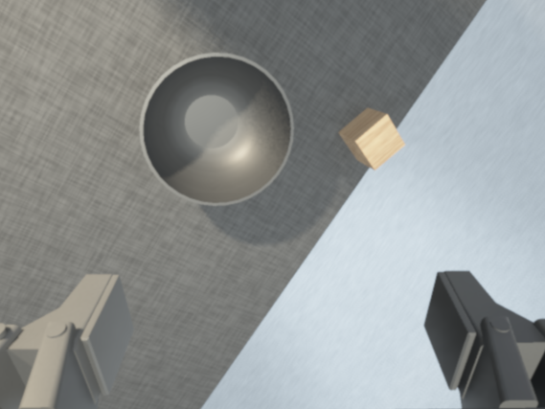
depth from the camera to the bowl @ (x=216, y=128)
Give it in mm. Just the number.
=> 442
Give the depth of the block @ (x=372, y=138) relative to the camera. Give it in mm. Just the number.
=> 451
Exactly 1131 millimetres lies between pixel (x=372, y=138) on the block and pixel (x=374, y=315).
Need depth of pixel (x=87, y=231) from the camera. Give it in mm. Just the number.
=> 442
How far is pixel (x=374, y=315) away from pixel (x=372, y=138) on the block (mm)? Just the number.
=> 1131
